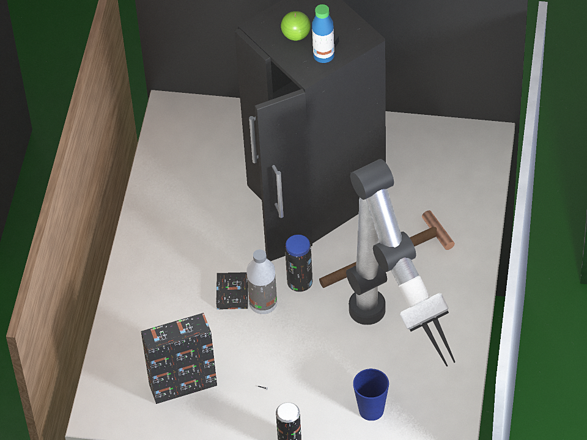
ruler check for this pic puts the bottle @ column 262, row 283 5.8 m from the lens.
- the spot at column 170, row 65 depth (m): 6.3
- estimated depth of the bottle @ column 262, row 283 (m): 5.8
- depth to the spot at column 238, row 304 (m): 5.9
